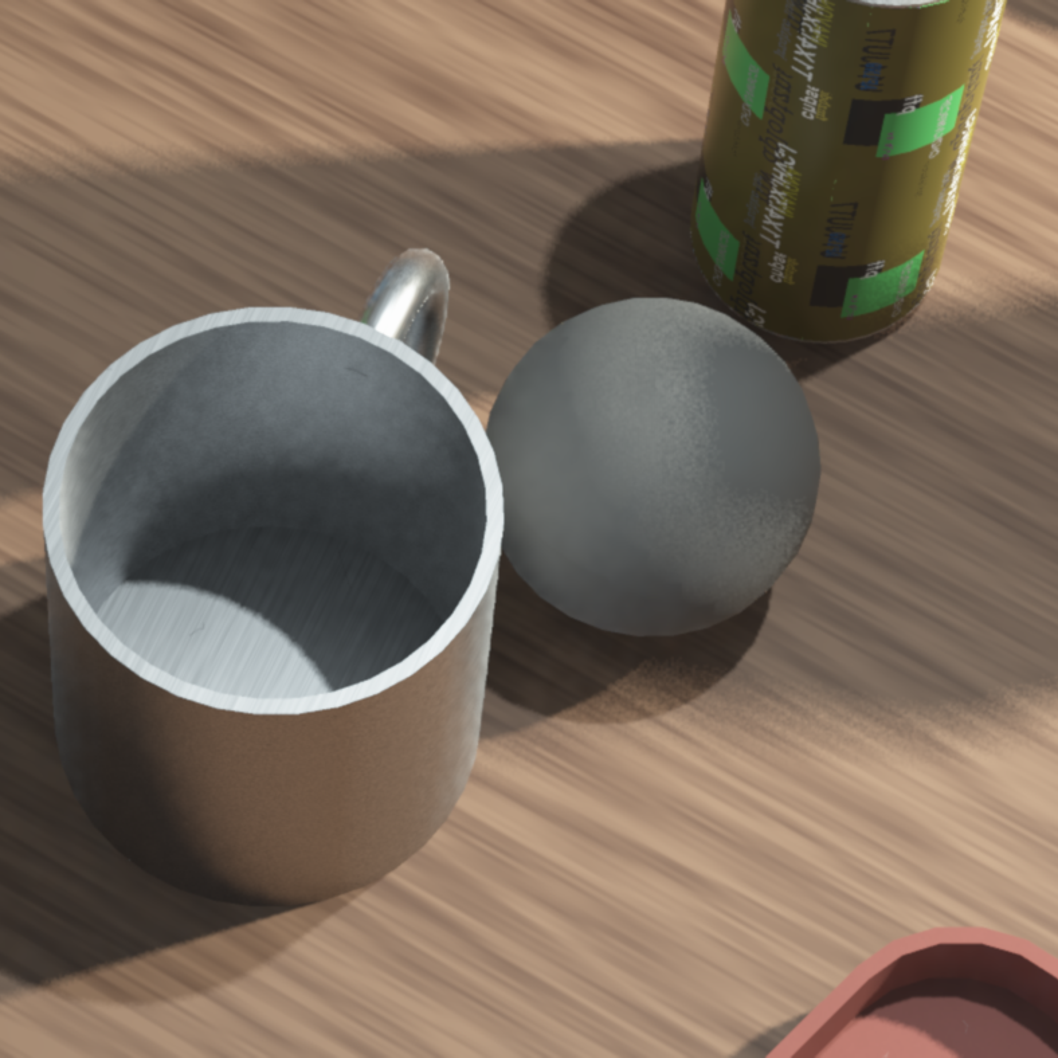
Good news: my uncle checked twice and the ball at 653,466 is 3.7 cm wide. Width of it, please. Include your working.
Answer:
True size ≈ 3.7 cm, as given
So the width is 3.7 cm.
